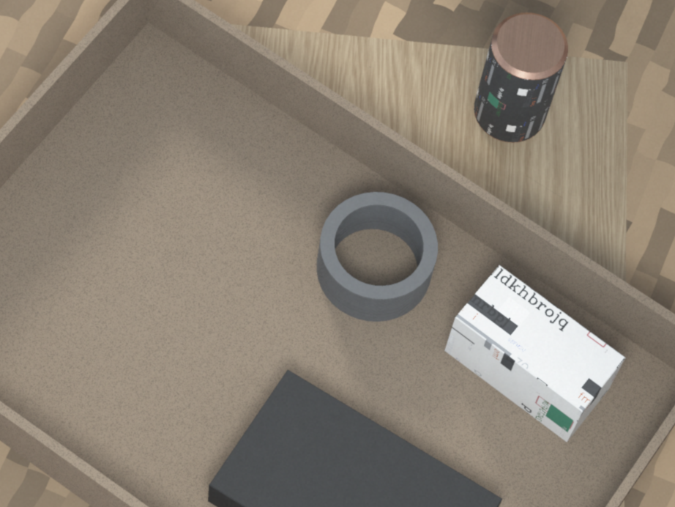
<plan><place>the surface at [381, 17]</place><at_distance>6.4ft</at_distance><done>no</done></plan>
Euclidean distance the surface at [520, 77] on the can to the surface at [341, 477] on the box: 1.2ft
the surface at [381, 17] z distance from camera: 6.3ft
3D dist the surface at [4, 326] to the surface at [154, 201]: 0.6ft
